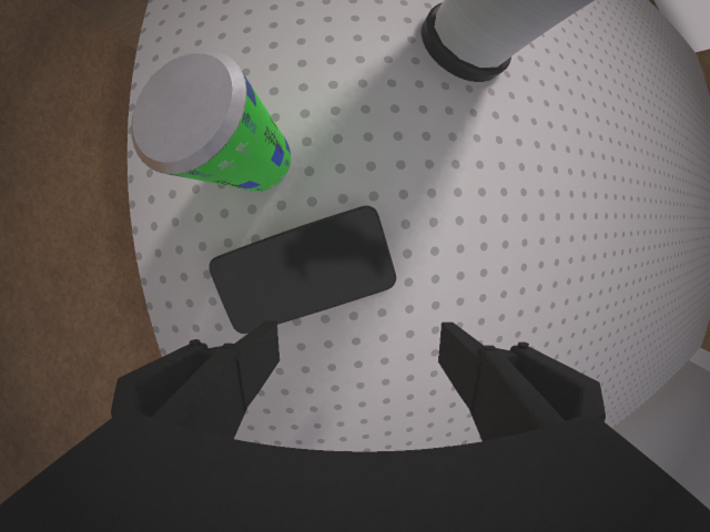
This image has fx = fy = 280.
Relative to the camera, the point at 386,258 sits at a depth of 22.4 cm.
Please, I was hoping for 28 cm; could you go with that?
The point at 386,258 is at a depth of 22.4 cm.
